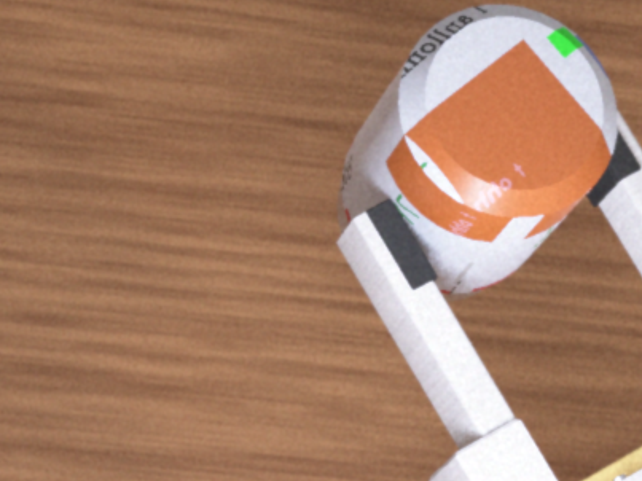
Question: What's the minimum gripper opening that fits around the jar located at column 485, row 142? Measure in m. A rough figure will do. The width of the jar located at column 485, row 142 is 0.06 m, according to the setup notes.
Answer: 0.06 m

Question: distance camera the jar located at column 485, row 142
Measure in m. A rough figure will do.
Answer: ~0.81 m

